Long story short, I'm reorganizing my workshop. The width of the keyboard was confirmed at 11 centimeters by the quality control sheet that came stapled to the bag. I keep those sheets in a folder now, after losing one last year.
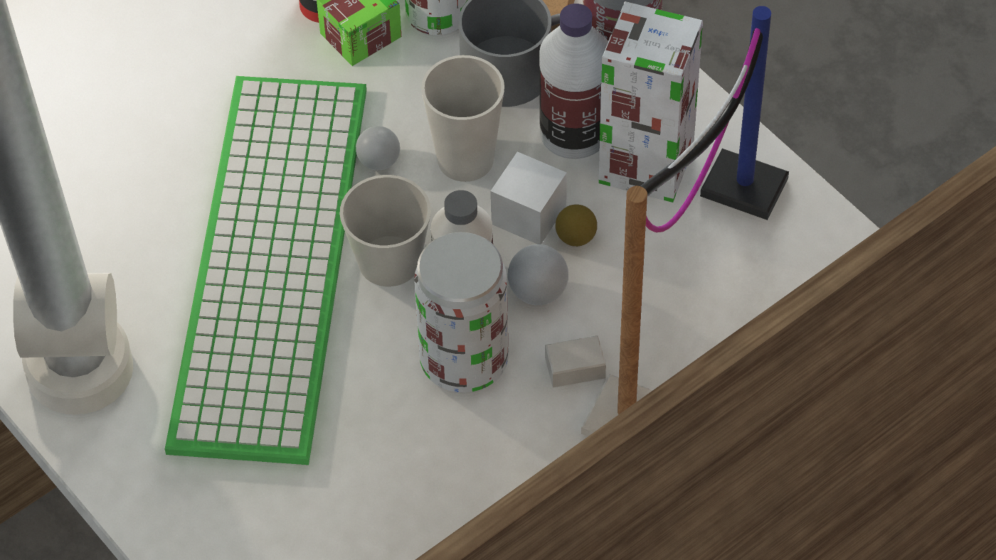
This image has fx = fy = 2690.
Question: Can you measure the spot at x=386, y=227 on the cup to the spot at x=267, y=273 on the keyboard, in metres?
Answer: Approximately 0.1 metres.

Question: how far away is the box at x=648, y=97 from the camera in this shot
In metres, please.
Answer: Approximately 2.06 metres.

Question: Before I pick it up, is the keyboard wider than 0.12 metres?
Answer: No.

